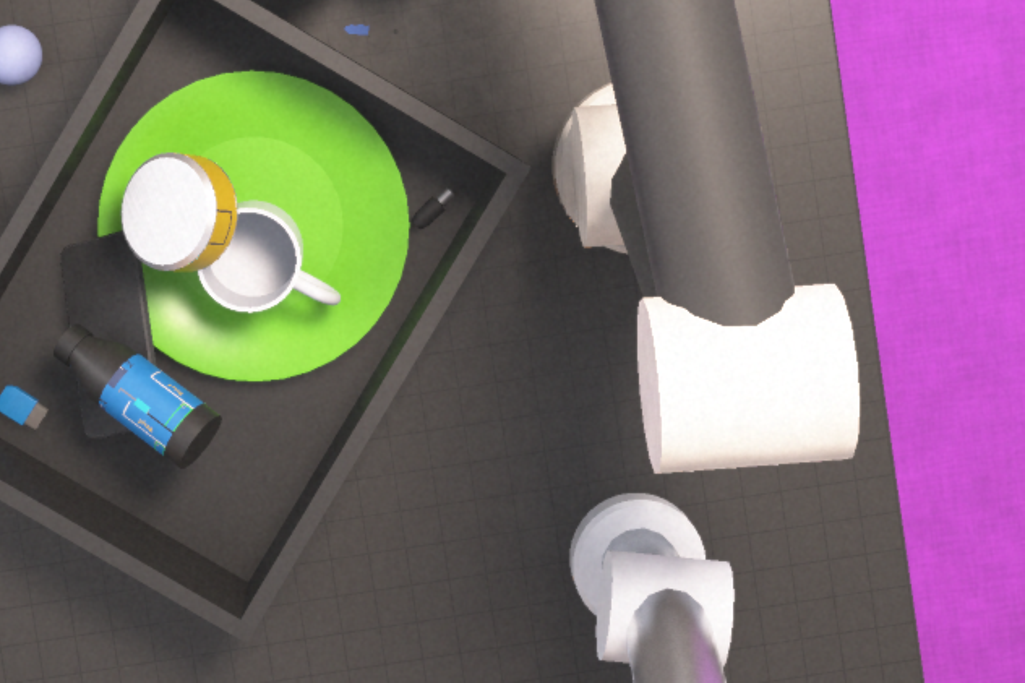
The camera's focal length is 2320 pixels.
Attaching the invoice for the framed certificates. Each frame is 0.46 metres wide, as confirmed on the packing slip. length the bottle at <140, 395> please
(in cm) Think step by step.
Depth ~ 168.6 cm
Edges: (61, 336), (207, 447)
Apparent span = sqrt((207 - 61)**2 + (447 - 336)**2) = 183 px
Physical span = depth * apparent span / focal length = 168.6 * 183 / 2320 = 13.3 cm
